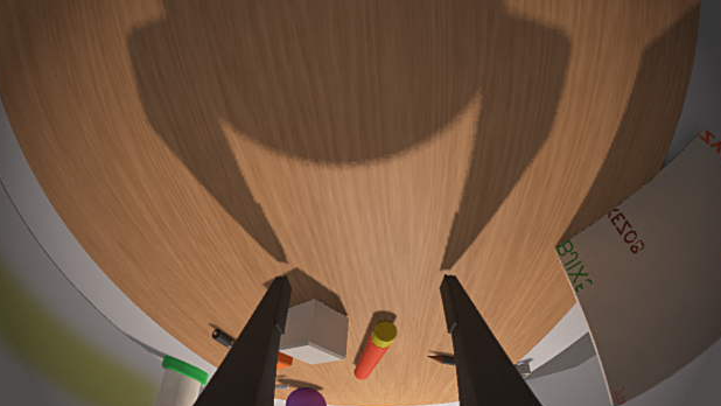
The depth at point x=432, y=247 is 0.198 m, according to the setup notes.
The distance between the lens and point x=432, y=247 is 0.198 m.
